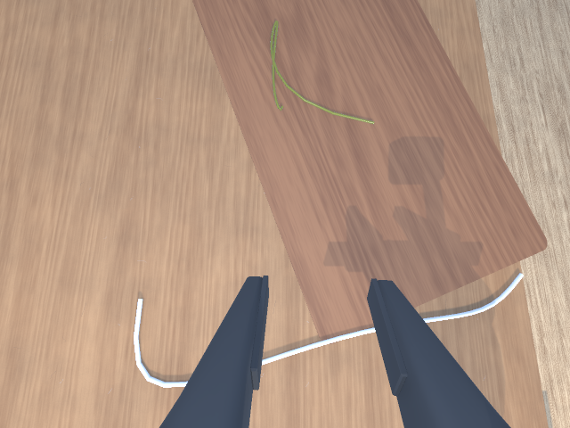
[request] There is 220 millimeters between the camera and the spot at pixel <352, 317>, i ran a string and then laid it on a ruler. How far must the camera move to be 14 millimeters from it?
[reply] 206 millimeters
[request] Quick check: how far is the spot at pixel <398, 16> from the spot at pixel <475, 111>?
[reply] 124 millimeters
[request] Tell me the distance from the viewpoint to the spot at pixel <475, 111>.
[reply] 269 millimeters
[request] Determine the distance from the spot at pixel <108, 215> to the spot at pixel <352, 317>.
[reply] 209 millimeters
